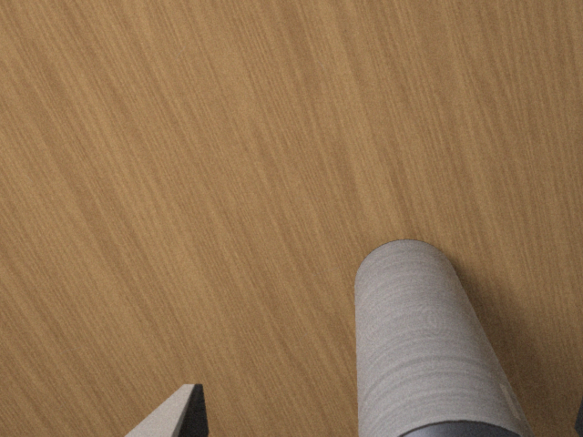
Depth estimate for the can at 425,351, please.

Around 14.8 centimetres

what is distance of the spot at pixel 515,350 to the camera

Around 25.5 centimetres

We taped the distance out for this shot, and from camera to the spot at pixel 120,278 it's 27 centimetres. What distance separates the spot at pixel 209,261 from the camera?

Around 26 centimetres

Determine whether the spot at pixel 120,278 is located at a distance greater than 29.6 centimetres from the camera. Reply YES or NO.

NO

